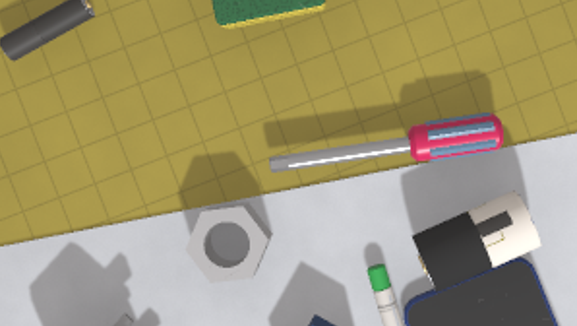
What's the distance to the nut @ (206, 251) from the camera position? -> 43.9cm
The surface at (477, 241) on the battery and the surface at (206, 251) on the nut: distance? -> 14.4cm
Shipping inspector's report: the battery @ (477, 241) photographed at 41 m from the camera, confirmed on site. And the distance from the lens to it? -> Roughly 41cm. The 41 m figure must have the wrong number or unit.
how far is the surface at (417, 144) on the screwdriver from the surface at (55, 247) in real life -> 20.8cm
